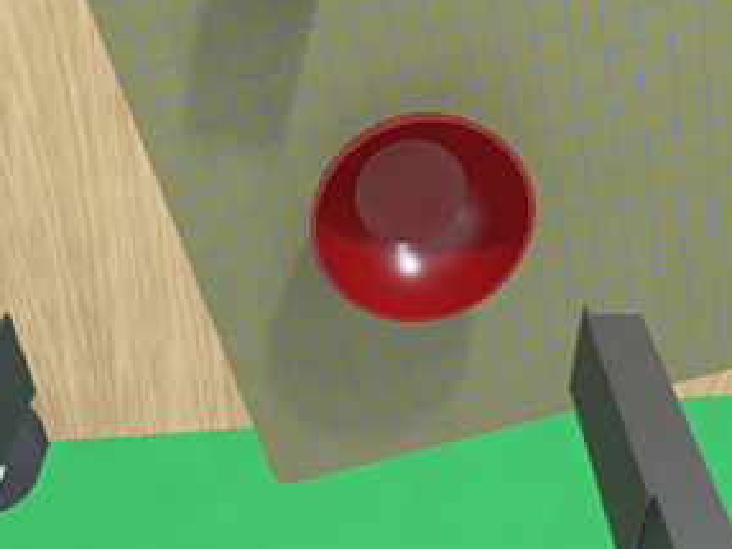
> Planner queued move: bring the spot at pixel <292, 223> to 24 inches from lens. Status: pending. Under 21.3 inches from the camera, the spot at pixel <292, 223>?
Yes.
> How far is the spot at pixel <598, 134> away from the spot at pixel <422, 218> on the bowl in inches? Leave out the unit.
4.1
